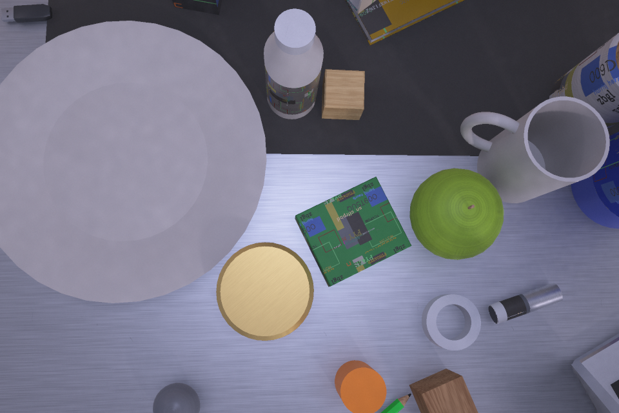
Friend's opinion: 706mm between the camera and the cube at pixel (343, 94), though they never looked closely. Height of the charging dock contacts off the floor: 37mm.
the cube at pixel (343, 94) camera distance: 535mm.
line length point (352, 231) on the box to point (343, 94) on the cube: 125mm.
